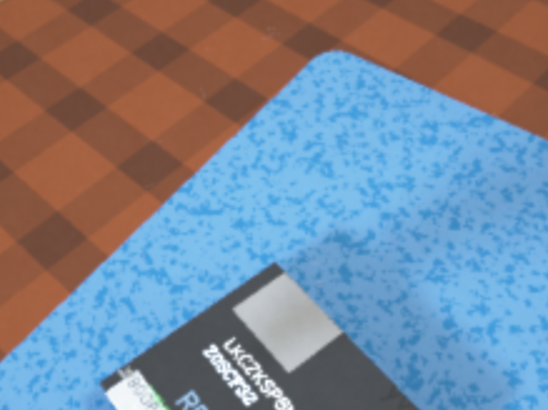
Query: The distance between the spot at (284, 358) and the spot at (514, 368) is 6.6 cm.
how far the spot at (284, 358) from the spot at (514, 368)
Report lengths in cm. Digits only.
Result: 6.6
